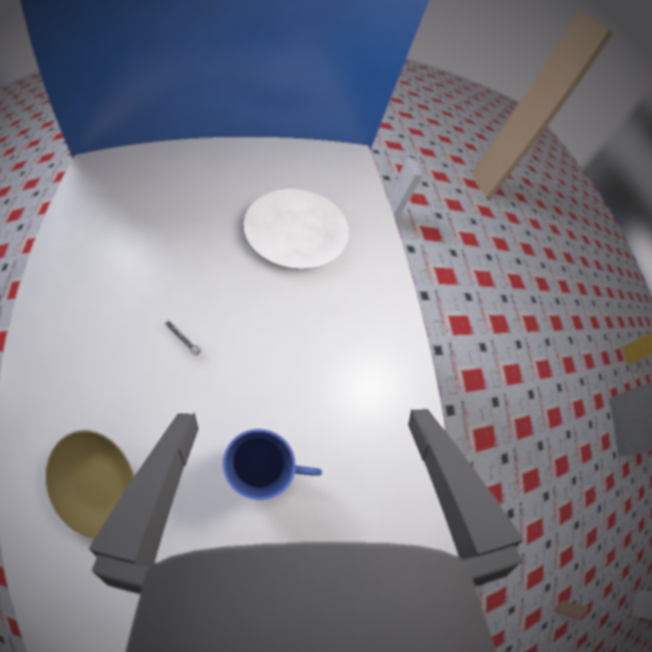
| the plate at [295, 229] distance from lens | 54.3 cm |
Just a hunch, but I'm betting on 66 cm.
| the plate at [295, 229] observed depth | 54.3 cm |
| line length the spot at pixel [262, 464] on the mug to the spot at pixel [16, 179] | 262.7 cm |
